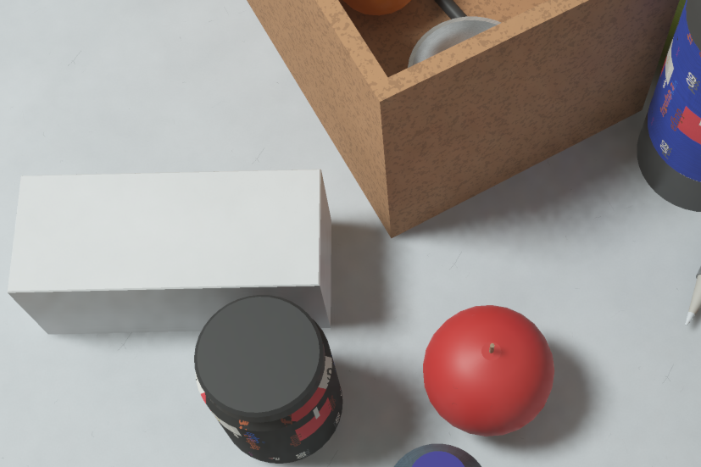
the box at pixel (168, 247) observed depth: 0.644 meters
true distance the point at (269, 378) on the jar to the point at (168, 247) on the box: 0.117 meters
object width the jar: 0.075 meters
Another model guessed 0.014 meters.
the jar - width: 0.075 meters
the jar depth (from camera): 0.585 meters
